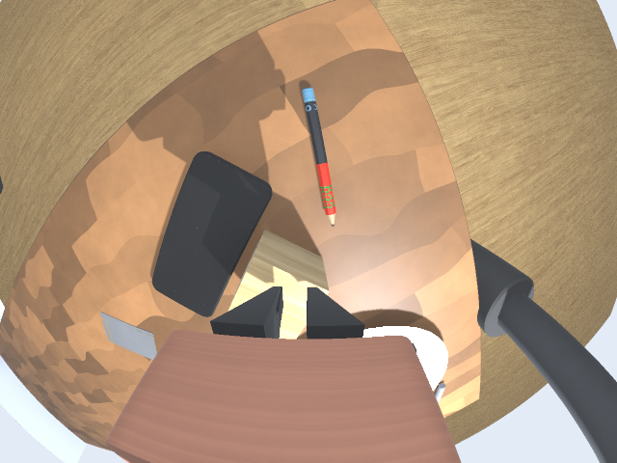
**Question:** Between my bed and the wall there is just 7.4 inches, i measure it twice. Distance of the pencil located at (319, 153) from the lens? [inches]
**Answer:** 6.8

